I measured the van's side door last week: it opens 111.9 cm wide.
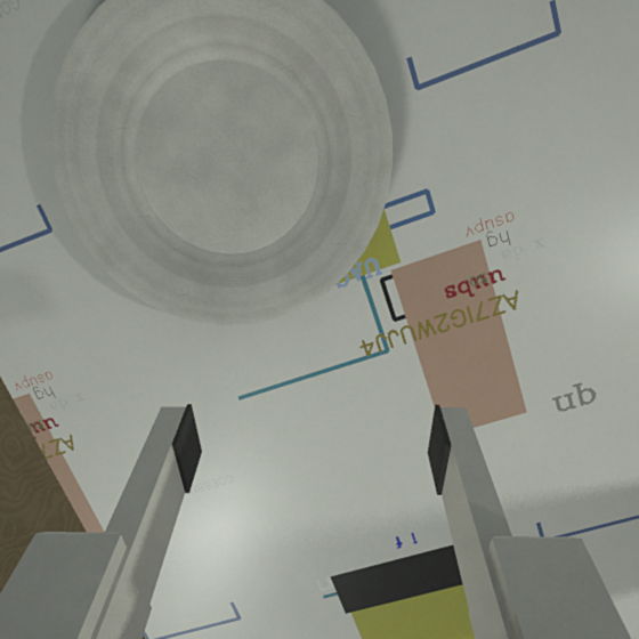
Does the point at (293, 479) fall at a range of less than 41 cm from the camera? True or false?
True
